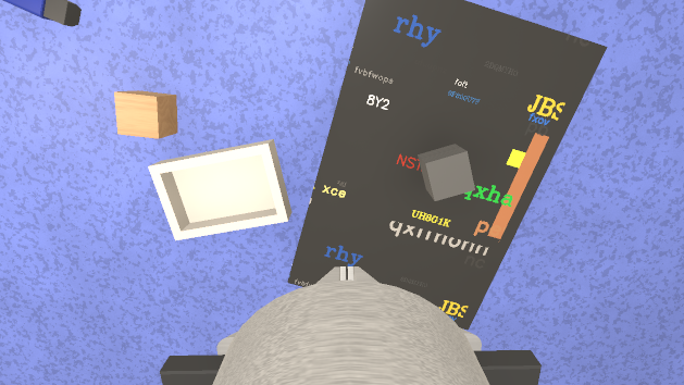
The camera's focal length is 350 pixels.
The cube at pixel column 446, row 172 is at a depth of 24.3cm.
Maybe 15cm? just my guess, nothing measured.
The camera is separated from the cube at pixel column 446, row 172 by 24.3cm.
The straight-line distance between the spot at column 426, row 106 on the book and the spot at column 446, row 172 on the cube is 5.3cm.
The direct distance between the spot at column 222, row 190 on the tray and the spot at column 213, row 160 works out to 3.7cm.
